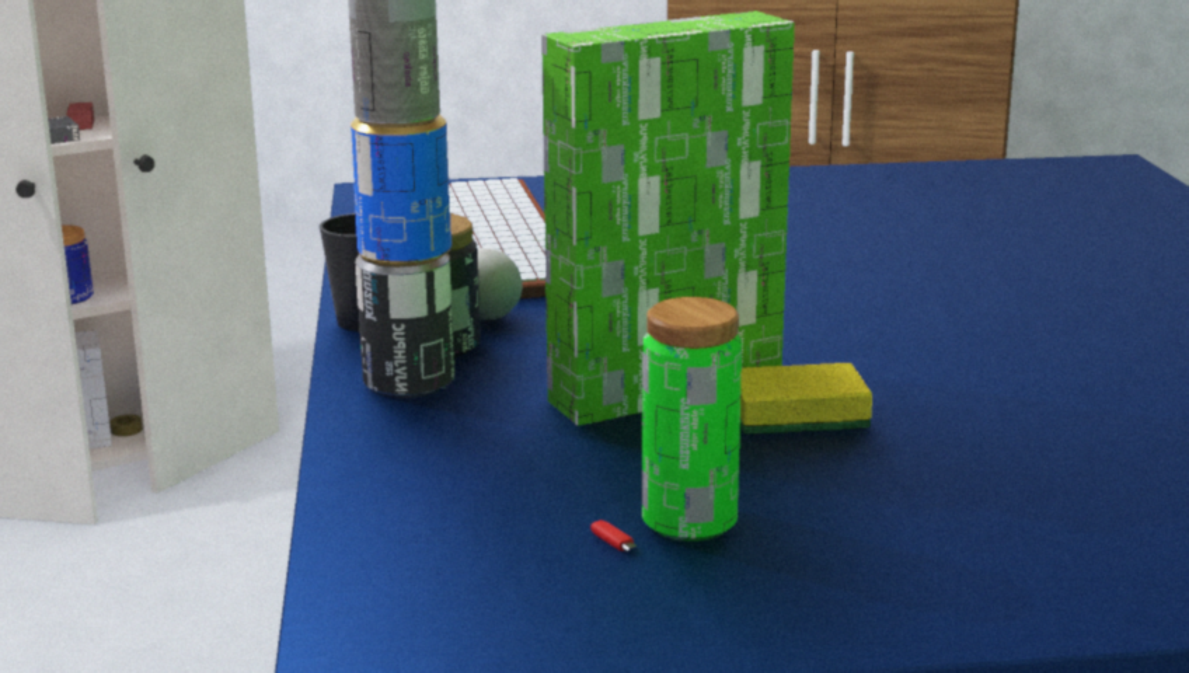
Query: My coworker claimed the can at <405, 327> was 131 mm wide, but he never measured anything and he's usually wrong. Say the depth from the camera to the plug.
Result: 1106 mm
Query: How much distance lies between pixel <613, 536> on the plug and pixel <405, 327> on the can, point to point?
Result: 299 mm
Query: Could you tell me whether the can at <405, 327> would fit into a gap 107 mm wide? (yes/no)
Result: yes
